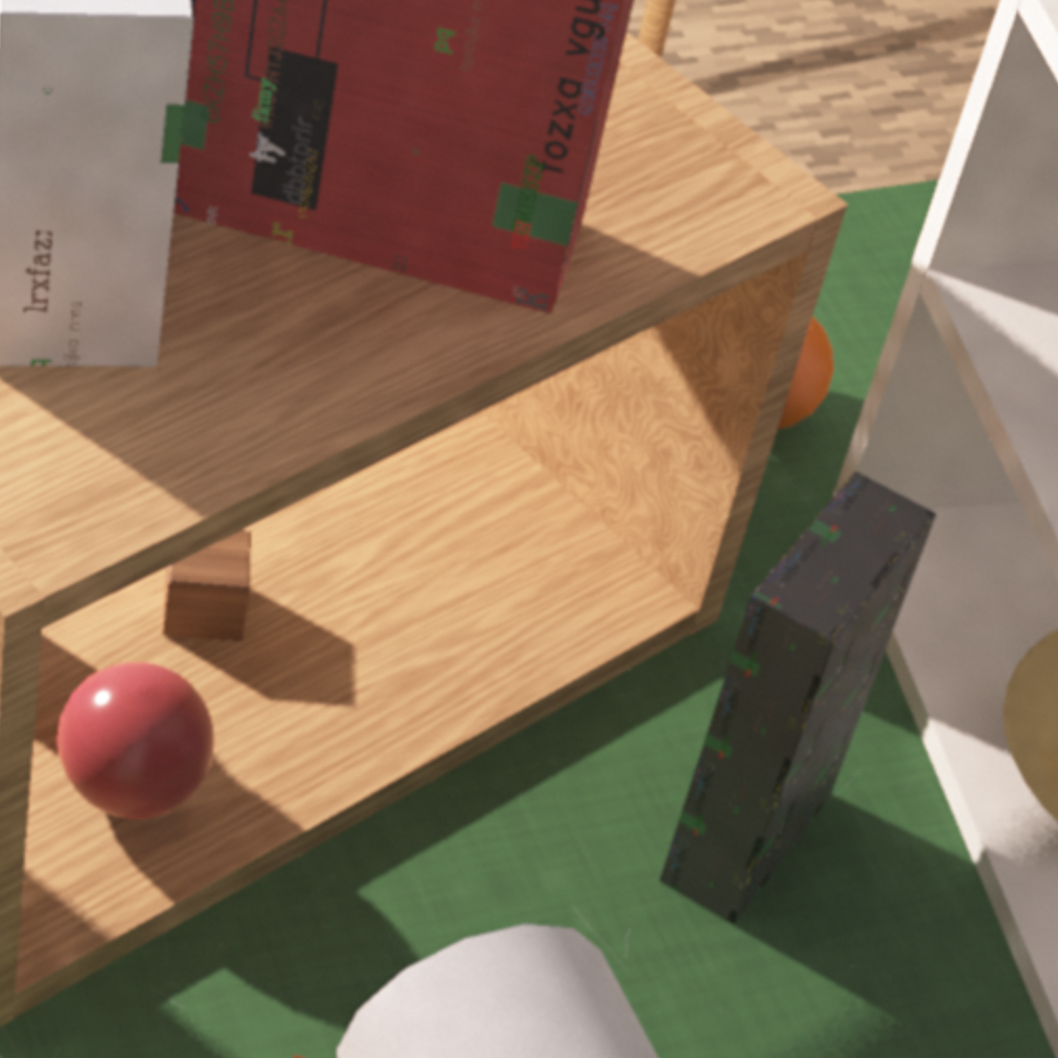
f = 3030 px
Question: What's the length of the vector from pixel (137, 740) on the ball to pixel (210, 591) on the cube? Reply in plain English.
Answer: Pixel (137, 740) on the ball and pixel (210, 591) on the cube are 4.7 inches apart.

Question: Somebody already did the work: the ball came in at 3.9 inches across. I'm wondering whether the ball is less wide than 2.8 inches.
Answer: no

